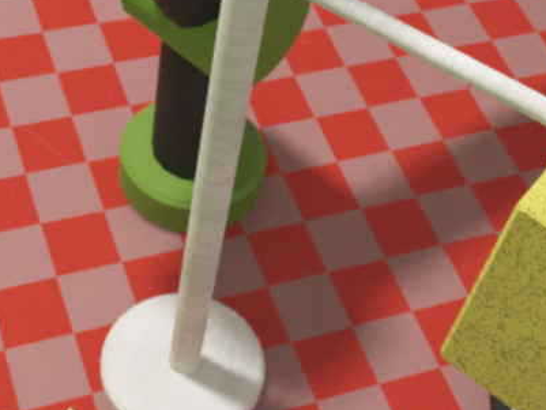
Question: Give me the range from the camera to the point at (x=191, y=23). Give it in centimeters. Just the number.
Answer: 67.1

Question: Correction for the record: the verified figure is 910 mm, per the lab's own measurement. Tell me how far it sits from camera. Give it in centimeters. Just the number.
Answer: 91

